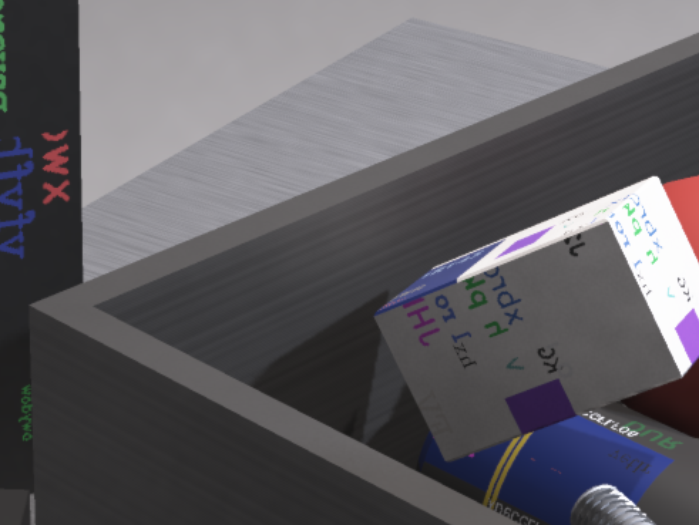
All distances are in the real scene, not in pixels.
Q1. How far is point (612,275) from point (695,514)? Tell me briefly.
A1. ~7.1 centimeters

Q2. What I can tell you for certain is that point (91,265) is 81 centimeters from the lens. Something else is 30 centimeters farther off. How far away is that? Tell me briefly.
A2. That comes to 111 centimeters.

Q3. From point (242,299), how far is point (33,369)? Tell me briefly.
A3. Straight line: 6 centimeters.

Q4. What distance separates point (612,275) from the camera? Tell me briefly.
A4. It's 54.2 centimeters away.

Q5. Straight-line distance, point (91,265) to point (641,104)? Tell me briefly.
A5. 22.8 centimeters

